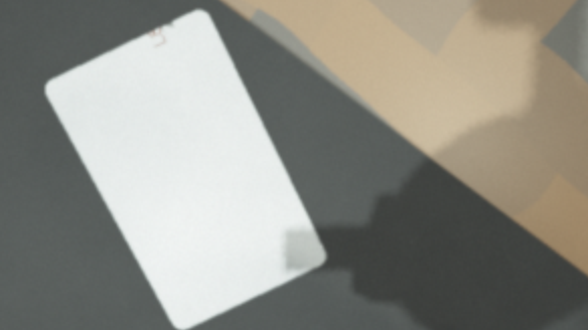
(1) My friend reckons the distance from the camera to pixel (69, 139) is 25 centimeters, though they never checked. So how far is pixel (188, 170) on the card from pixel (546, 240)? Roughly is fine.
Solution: About 12 centimeters, straight-line.
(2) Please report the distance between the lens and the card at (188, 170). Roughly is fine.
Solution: The camera is 17 centimeters from the card at (188, 170).
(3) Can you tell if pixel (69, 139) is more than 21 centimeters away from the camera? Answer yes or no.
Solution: No.
